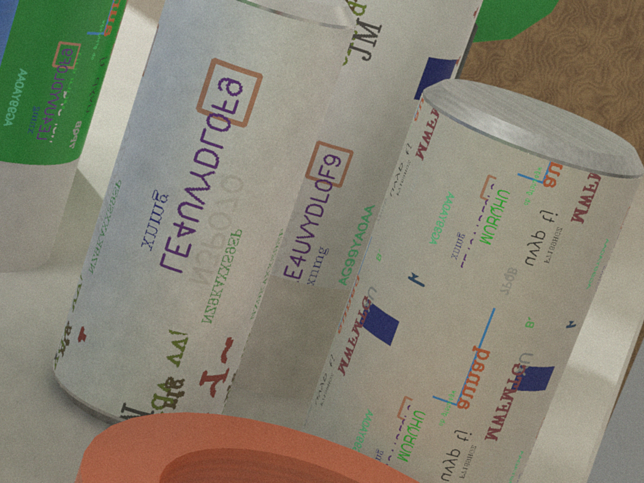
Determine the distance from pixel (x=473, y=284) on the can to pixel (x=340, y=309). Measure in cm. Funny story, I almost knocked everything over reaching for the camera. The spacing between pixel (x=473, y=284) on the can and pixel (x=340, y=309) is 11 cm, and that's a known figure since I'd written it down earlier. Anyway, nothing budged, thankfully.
Straight-line distance, pixel (x=473, y=284) on the can to pixel (x=340, y=309): 11 cm.
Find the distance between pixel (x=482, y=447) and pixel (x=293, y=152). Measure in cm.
The direct distance between pixel (x=482, y=447) and pixel (x=293, y=152) works out to 10.8 cm.
